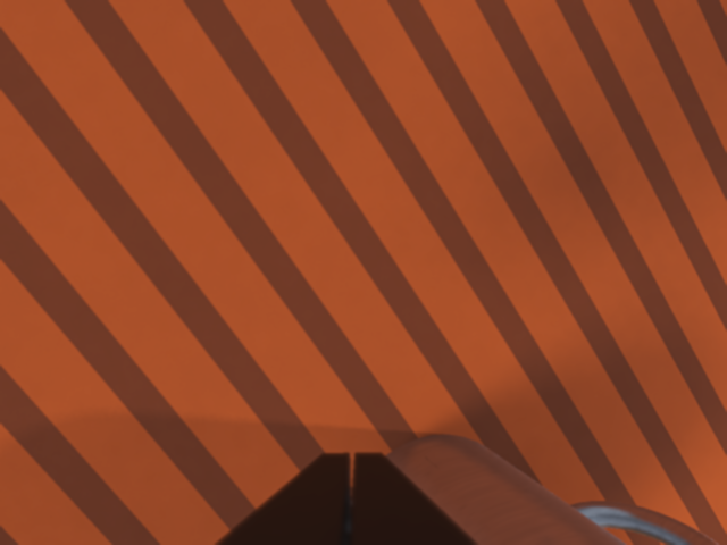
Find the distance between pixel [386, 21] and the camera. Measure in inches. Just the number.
8.9
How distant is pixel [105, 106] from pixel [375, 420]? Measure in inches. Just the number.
5.8
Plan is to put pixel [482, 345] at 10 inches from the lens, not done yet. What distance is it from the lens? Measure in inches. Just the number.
9.8
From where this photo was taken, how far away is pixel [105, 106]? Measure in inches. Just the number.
7.9
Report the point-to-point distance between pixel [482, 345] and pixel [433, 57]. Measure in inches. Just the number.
4.6
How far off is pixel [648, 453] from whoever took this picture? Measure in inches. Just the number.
11
